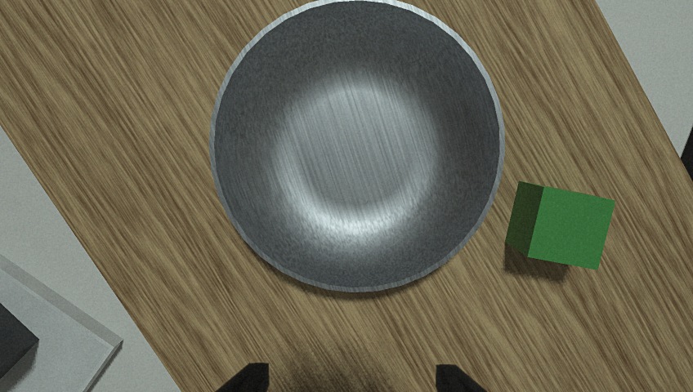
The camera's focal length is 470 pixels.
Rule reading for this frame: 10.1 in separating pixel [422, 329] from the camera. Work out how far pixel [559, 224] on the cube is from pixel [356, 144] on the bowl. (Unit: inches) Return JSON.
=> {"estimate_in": 4.1}
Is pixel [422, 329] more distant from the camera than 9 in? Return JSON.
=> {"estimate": true}
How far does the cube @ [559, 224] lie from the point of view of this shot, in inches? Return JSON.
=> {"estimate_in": 8.5}
